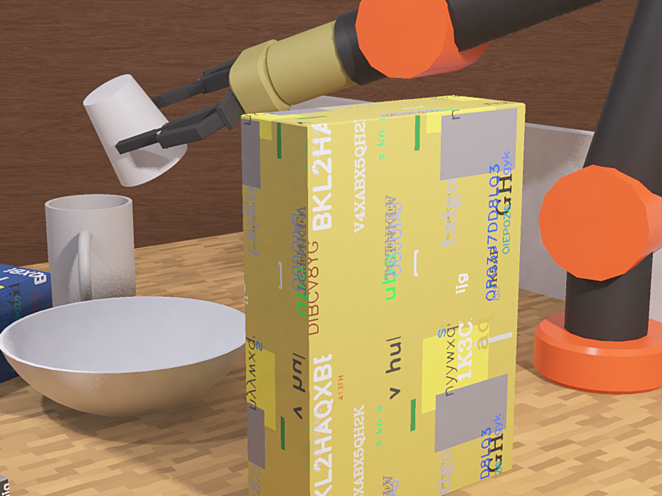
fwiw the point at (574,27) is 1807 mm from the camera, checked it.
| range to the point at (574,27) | 1807 mm. |
